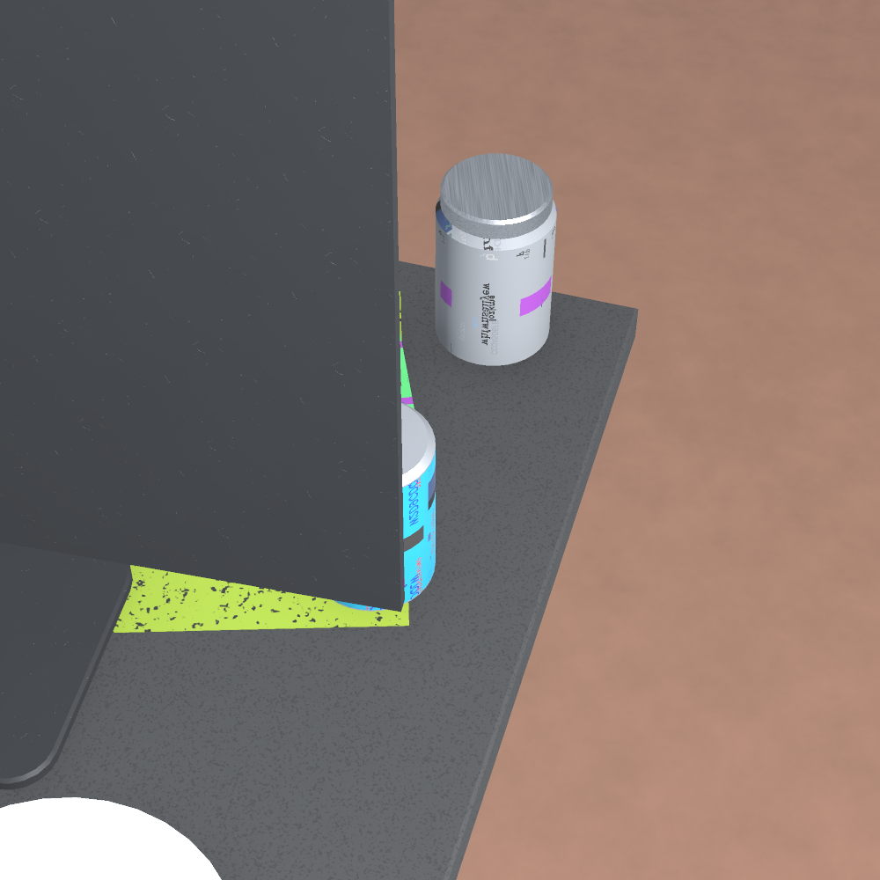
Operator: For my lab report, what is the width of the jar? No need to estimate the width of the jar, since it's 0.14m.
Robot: 0.14m.
